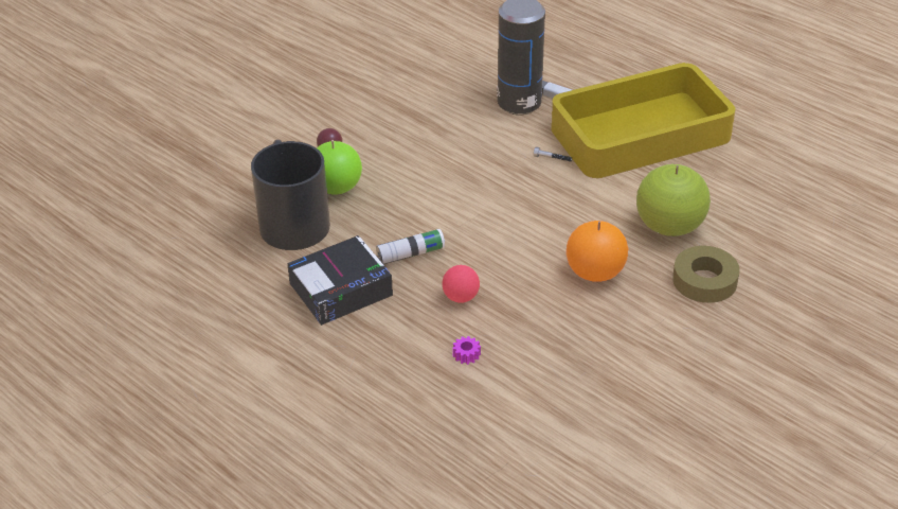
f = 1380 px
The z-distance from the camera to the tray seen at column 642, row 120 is 1.62 meters.
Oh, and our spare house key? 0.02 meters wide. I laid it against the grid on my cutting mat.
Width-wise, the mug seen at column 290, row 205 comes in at 0.07 meters.
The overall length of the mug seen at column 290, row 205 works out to 0.11 meters.
